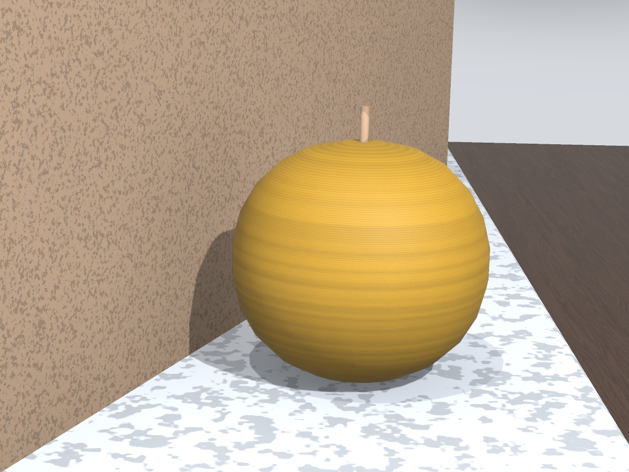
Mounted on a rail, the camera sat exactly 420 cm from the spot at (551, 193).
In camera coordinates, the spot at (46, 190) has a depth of 33 cm.
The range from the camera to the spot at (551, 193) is 420 cm.
